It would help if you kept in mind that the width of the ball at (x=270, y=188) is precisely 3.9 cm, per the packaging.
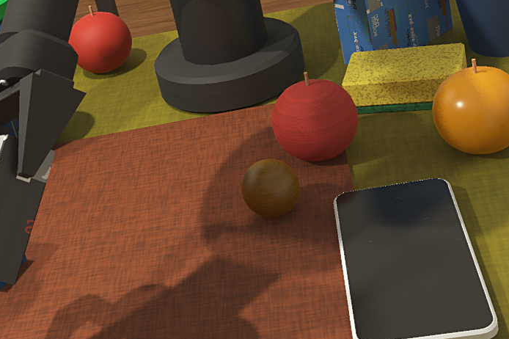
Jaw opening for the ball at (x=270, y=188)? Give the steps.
Real size ≈ 3.9 cm (from the question)
Answer: 3.9 cm
